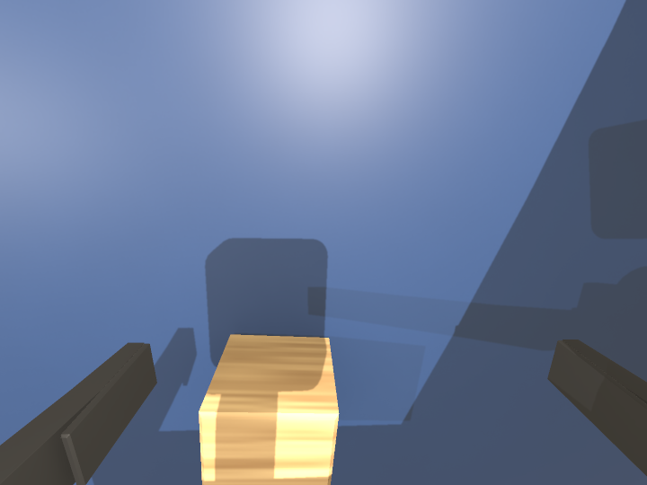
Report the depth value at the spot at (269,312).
0.125 metres.
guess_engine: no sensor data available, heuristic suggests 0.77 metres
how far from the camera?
0.125 metres.
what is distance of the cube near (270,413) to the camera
0.089 metres.
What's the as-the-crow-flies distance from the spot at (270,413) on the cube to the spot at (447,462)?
0.123 metres.
